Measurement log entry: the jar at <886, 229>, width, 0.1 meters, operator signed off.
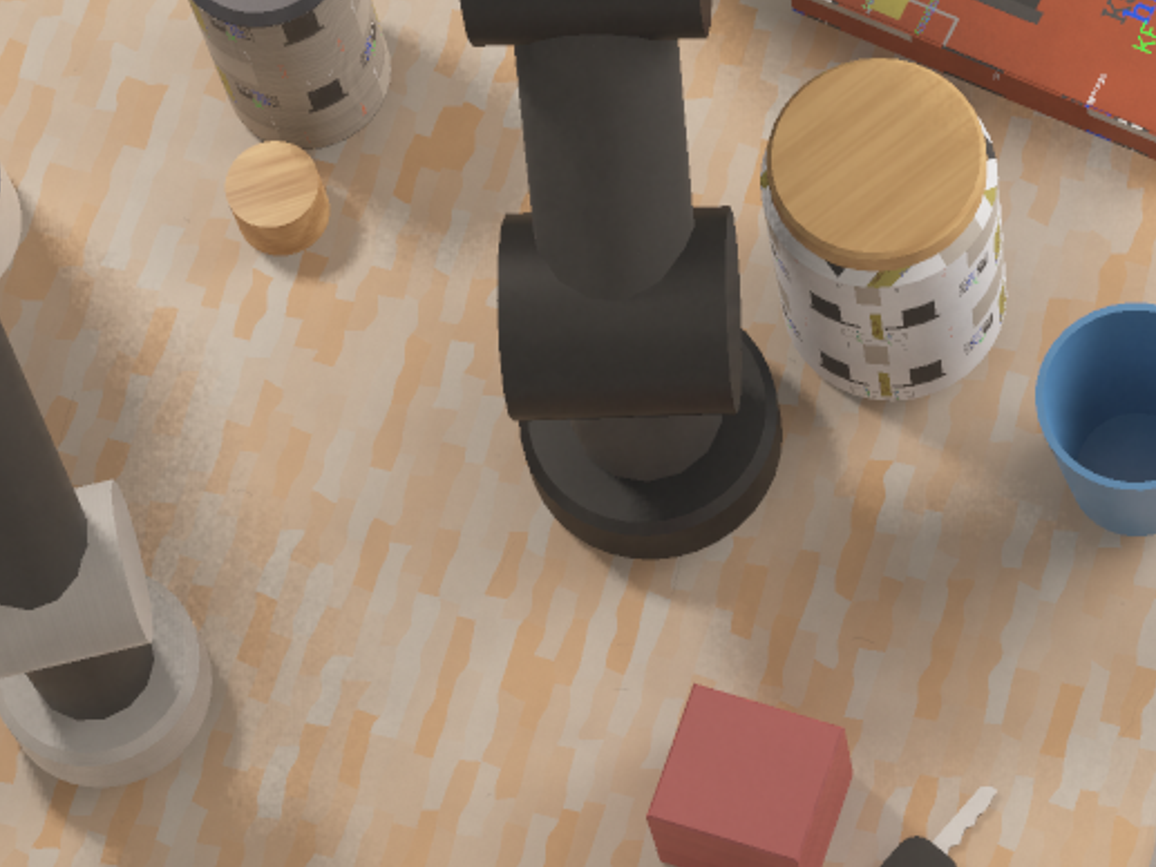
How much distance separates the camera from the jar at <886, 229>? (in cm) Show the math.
Actual size = 10.0 cm, as given
Endpoints: (771, 237), (1000, 220)
Size in the image = sqrt((1000 - 771)^2 + (237 - 220)^2) = 230 px
Focal length ≈ 5040 px
Distance from the camera = focal length * actual size / size in the image = 5040 * 10.0 / 230 = 219.1 cm
